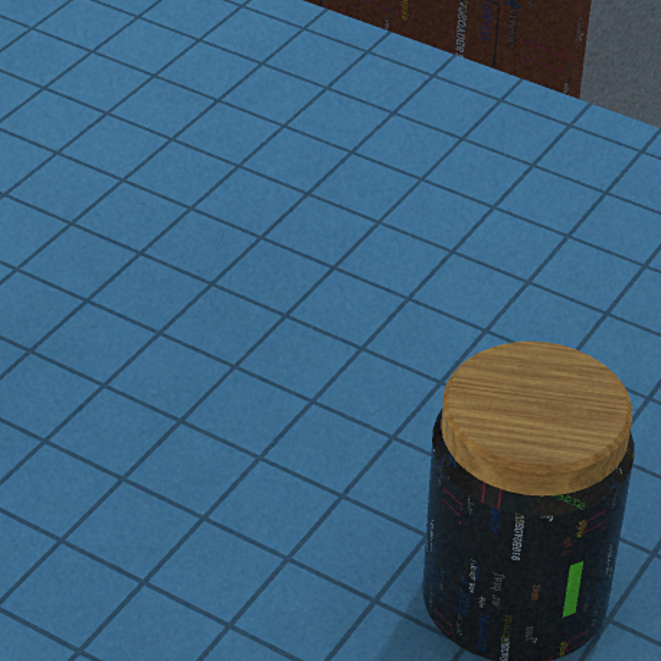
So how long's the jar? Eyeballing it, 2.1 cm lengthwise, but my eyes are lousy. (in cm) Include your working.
Distance from the camera ≈ 68.0 cm
Opposite edges: (495, 659), (551, 343)
Apparent size = sqrt((551 - 495)^2 + (659 - 343)^2) = 321 px
Focal length ≈ 1870 px
Real size = distance from the camera * apparent size / focal length = 68.0 * 321 / 1870 = 11.7 cm
